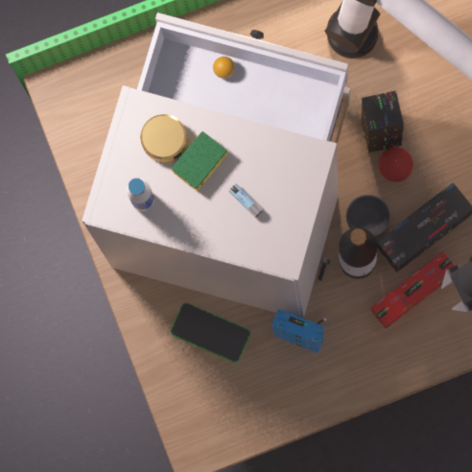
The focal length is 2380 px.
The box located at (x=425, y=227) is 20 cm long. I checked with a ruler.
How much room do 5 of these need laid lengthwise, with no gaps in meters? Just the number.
1
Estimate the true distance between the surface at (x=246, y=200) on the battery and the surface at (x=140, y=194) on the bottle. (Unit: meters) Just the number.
0.21
